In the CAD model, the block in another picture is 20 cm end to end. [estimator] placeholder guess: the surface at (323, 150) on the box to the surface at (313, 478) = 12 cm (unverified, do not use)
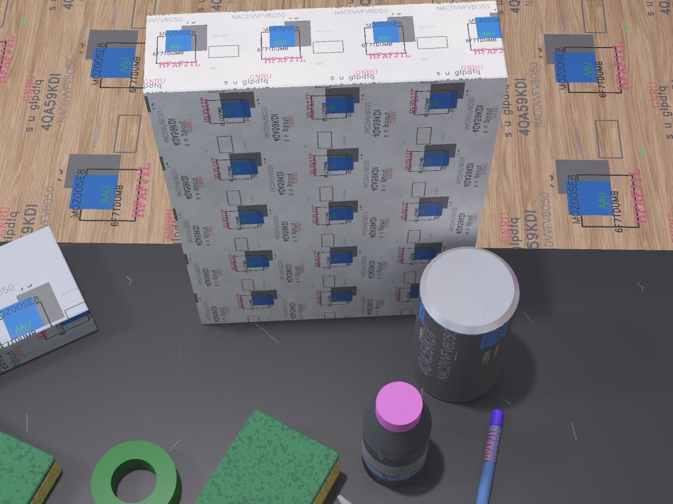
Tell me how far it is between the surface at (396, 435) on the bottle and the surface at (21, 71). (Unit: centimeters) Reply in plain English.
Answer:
Estimated: 150.5 cm.
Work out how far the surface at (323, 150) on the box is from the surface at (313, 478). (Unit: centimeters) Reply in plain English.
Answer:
Estimated: 23.3 cm.
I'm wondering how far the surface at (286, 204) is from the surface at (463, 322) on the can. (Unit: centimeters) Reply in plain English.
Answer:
Somewhere around 13.7 cm.
